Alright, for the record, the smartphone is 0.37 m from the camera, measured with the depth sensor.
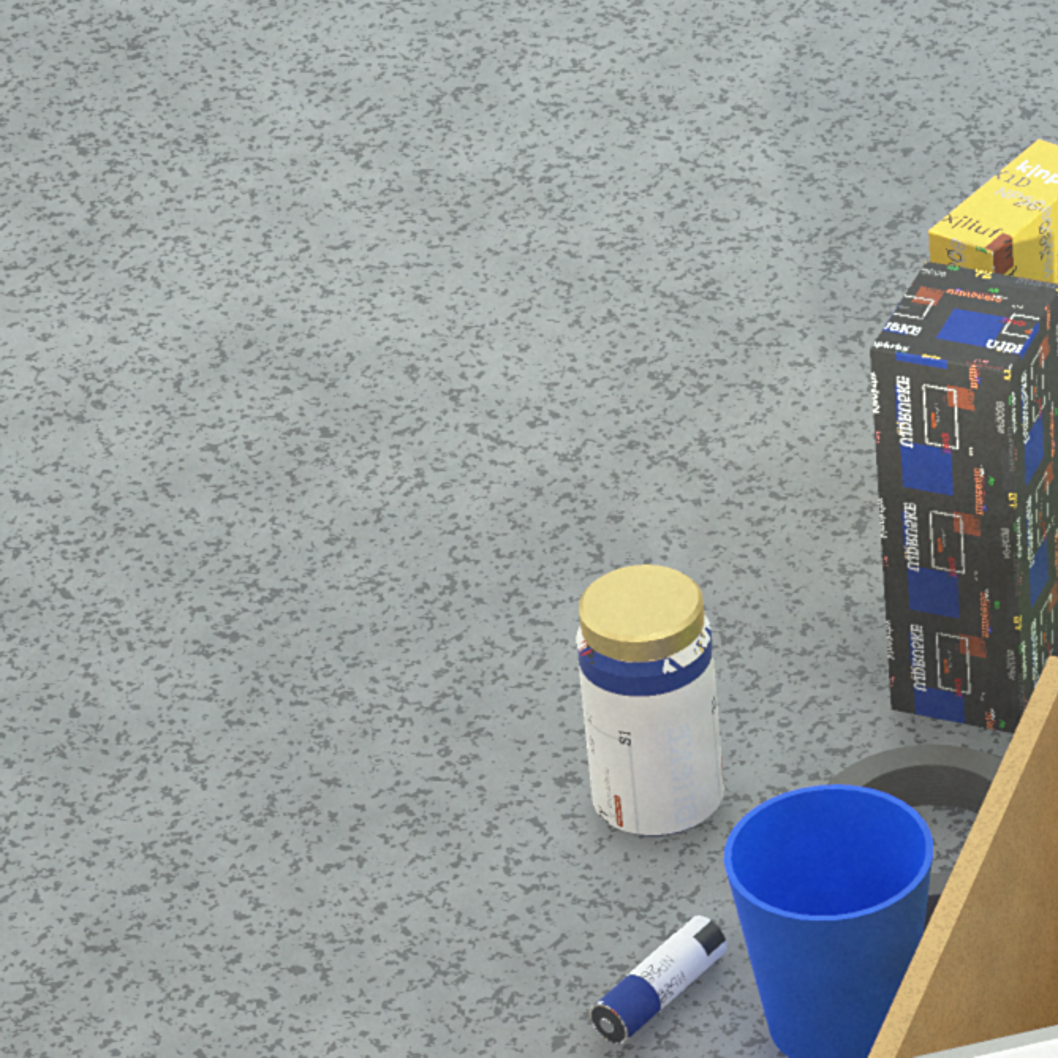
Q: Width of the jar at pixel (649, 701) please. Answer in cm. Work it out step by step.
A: Depth ≈ 250.3 cm
Endpoints: (584, 707), (715, 694)
Apparent size = sqrt((715 - 584)^2 + (707 - 694)^2) = 132 px
Focal length ≈ 5610 px
True size = depth * apparent size / focal length = 250.3 * 132 / 5610 = 5.9 cm
